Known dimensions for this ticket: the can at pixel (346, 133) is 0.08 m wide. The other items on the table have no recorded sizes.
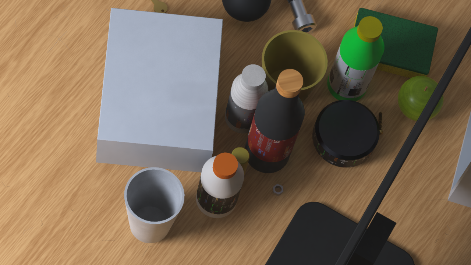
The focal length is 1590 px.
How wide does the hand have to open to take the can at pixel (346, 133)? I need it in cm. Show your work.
True size = 8.0 cm (from the question)
There's nothing to calculate: the width is 8.0 cm.
